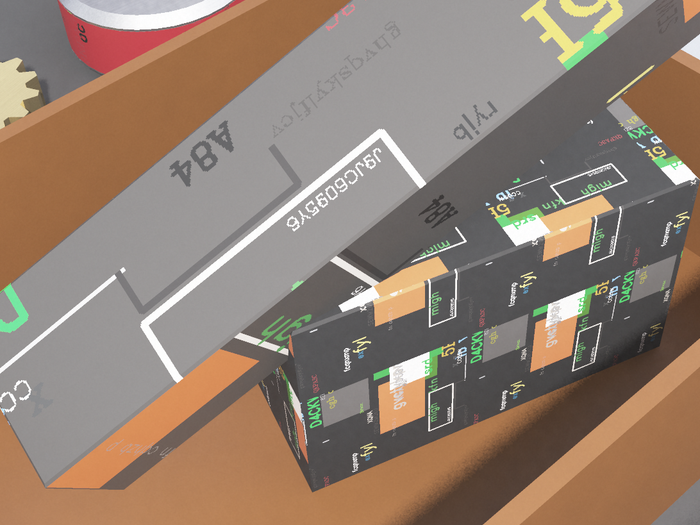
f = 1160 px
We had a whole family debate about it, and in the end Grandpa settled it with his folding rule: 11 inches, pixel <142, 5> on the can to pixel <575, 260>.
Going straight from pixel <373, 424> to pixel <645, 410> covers 4 inches.
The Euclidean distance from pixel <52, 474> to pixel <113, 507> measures 4 inches.
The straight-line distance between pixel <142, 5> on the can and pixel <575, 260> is 11 inches.
